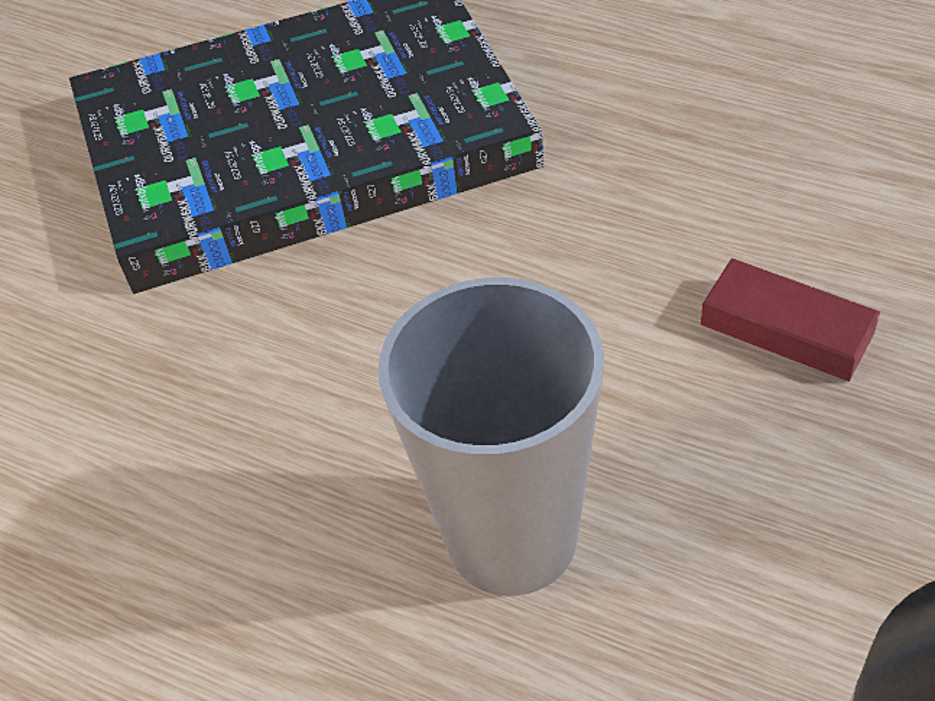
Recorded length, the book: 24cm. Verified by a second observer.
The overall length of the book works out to 24cm.
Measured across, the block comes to 4cm.
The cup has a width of 8cm.
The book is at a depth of 70cm.
